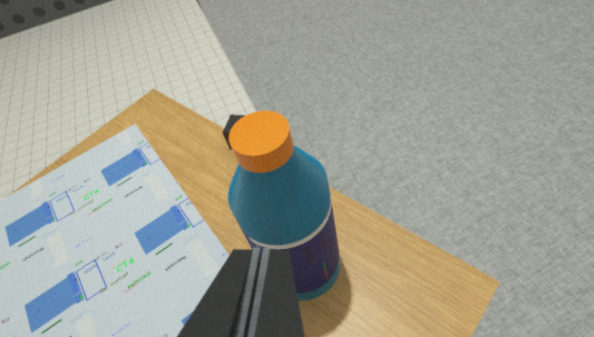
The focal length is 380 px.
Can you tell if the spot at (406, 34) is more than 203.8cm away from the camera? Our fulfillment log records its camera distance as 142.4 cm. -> No.
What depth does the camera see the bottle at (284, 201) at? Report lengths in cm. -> 17.5
